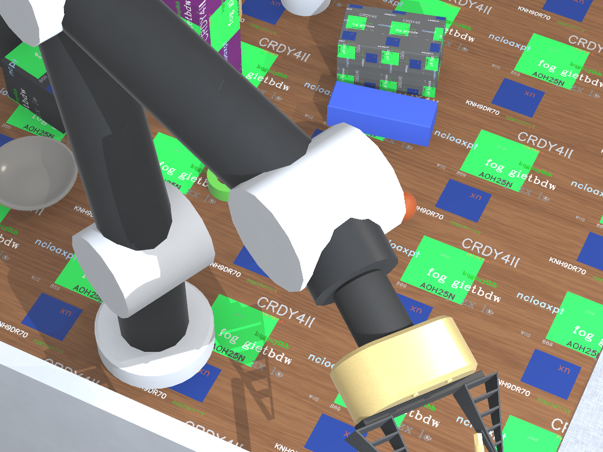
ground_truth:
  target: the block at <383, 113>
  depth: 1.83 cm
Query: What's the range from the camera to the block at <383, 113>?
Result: That 1.83 cm doesn't fit this picture. I'd estimate 1.83m.
